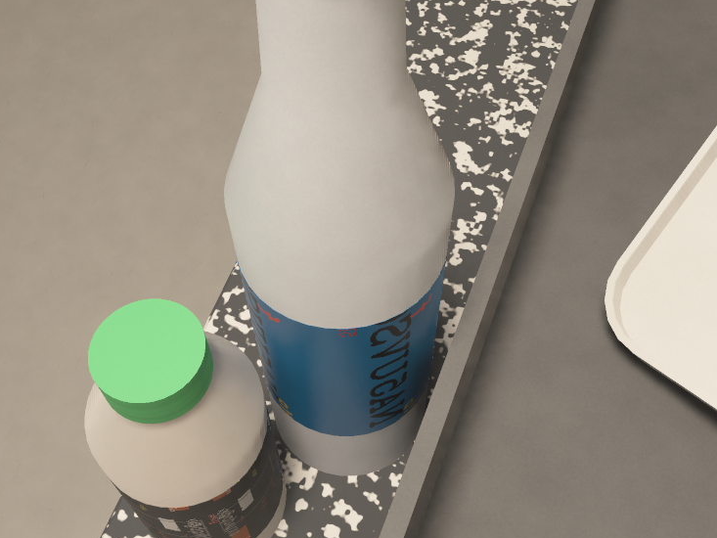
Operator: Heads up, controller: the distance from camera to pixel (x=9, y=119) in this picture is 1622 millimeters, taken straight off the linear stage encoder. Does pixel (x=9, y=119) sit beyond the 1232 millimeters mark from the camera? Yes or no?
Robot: Yes
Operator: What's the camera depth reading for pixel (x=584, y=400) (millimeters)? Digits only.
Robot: 328
